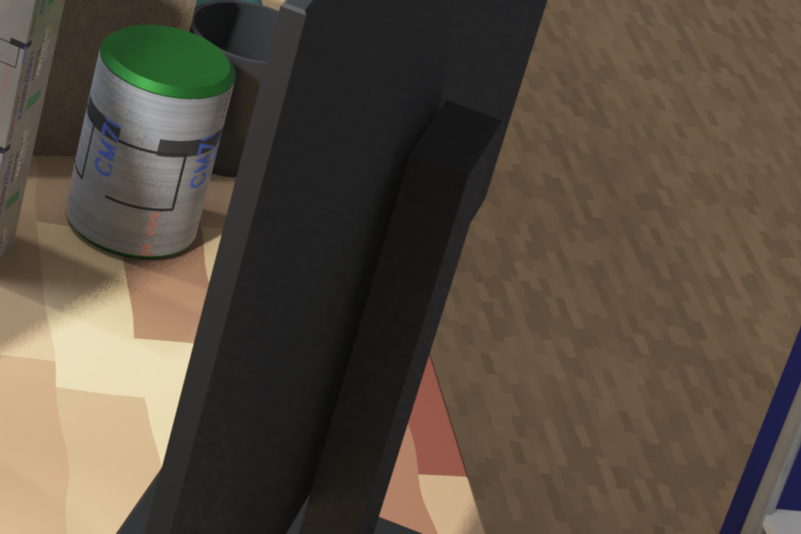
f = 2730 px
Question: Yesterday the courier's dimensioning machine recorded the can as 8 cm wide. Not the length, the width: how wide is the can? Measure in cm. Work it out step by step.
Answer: True size = 8.0 cm (given)
There's nothing to calculate: the width is 8.0 cm.
